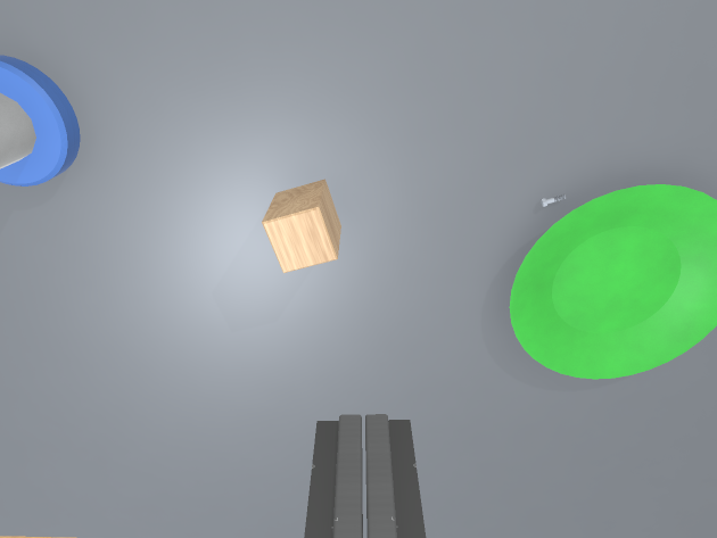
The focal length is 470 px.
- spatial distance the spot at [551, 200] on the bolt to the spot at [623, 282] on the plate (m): 0.108
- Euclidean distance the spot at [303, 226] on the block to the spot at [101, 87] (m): 0.179
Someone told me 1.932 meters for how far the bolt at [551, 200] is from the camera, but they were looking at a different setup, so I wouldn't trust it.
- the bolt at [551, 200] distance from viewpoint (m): 0.368
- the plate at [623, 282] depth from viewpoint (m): 0.404
